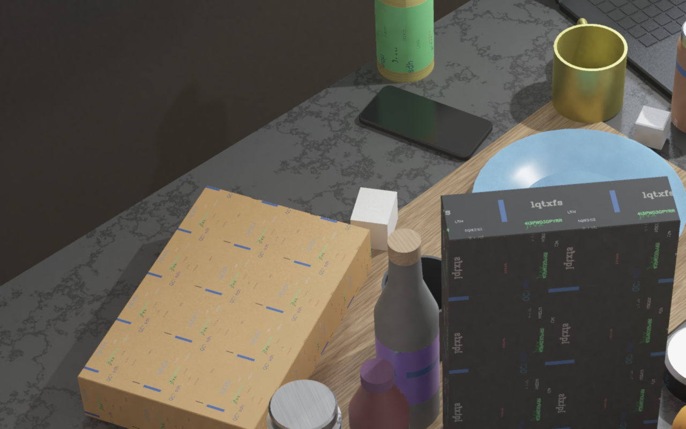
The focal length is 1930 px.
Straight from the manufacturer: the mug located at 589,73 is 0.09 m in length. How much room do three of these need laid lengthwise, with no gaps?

0.27 m

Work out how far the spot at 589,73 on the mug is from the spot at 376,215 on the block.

0.24 m

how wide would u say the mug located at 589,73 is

0.06 m

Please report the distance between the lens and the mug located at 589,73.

1.71 m

